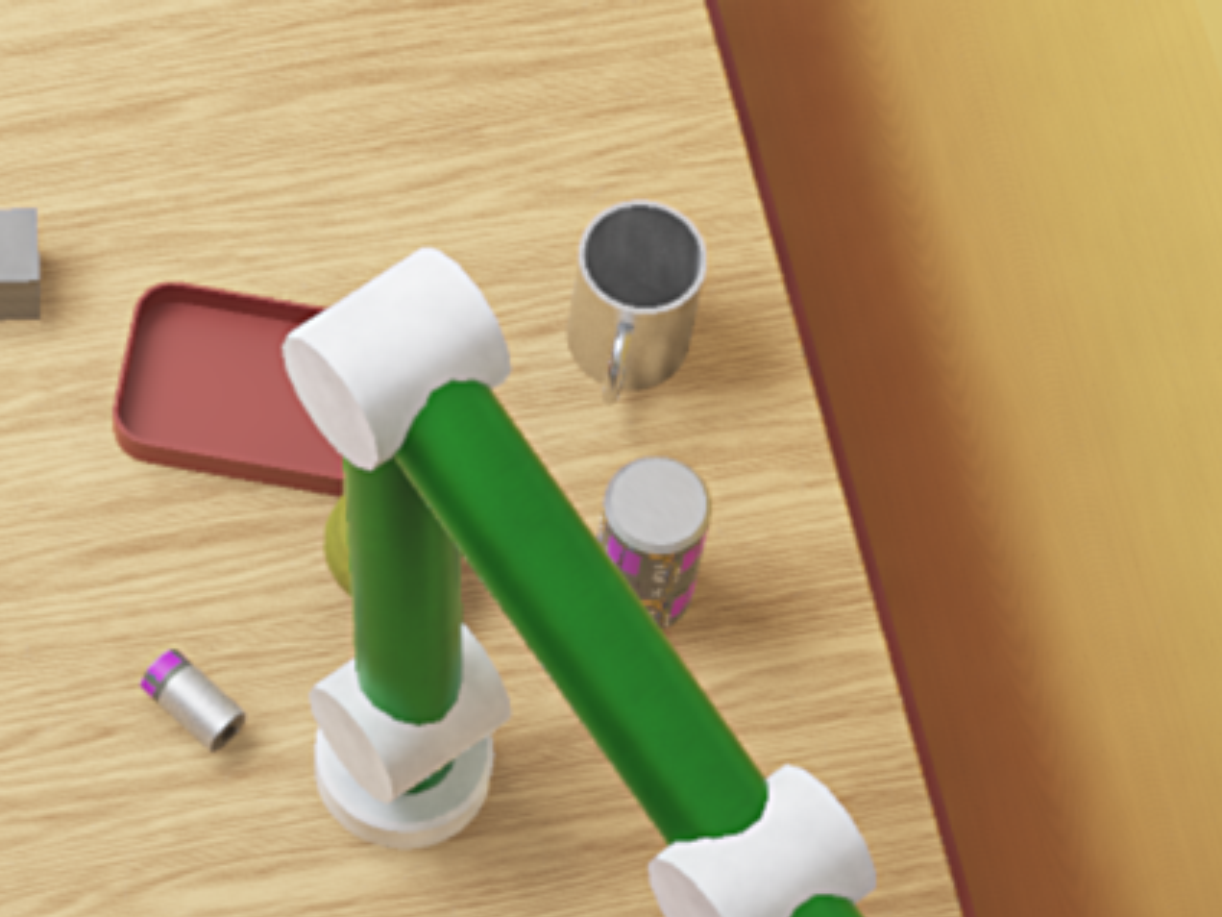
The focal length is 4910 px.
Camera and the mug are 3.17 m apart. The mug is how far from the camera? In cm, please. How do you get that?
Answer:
Distance: about 317.0 cm (as stated)
No estimate is needed, so the answer is 317.0 cm.
